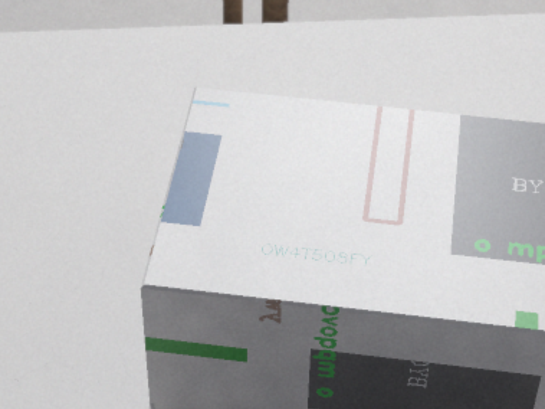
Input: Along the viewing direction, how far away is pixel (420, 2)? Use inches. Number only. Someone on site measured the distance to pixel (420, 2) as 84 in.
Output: 84
